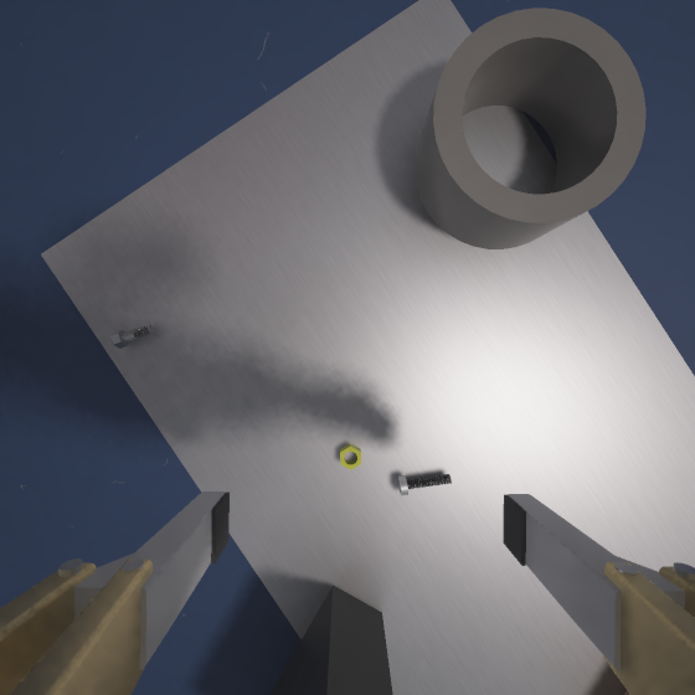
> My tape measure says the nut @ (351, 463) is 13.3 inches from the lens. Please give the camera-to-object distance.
13.3 inches
